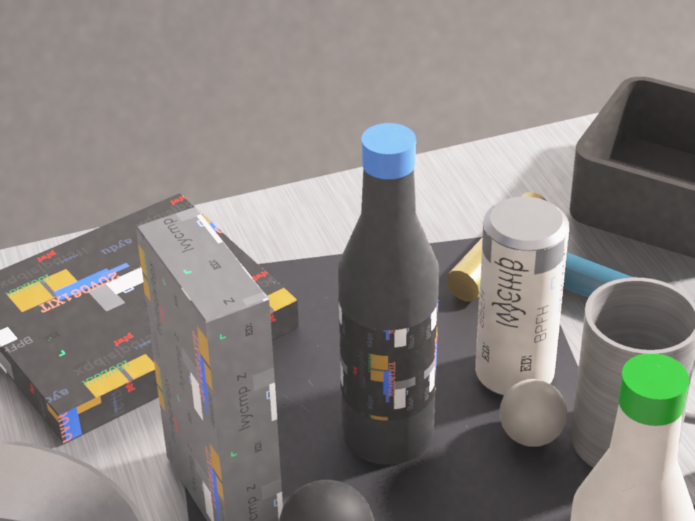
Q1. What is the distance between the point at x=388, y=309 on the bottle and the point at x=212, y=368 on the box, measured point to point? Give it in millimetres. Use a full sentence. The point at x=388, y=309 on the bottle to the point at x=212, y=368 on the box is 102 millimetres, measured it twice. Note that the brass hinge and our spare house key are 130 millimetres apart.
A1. As the crow flies, the point at x=388, y=309 on the bottle to the point at x=212, y=368 on the box is 102 millimetres.

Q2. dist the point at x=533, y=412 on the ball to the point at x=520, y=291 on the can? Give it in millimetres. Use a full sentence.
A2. Measured in 3D, the distance from the point at x=533, y=412 on the ball to the point at x=520, y=291 on the can is 63 millimetres.

